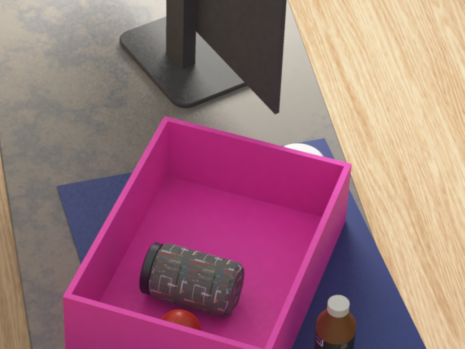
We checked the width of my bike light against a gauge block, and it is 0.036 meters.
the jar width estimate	0.08 meters
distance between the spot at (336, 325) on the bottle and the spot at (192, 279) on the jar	0.23 meters
